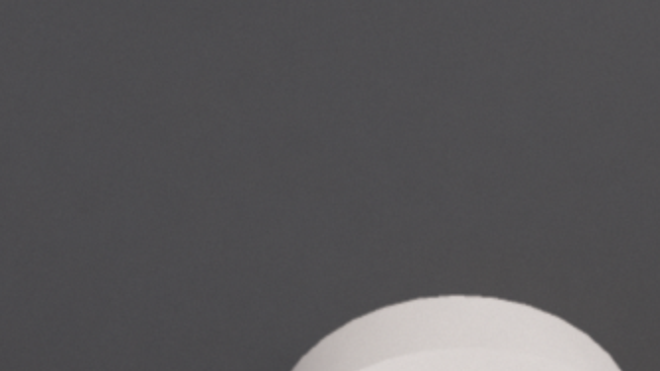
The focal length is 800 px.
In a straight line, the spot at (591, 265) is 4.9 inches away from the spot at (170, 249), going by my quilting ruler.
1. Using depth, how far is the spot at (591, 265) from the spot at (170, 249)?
4.9 inches.
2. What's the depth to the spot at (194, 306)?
9.7 inches.
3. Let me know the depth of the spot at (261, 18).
8.3 inches.
